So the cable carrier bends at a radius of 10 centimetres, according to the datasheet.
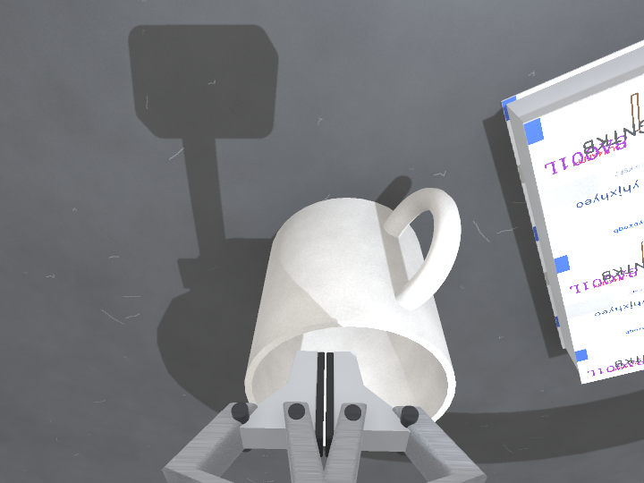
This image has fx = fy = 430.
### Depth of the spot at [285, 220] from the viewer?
23.2 centimetres.

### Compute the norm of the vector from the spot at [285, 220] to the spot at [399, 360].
9.7 centimetres.

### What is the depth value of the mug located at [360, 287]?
16.7 centimetres.

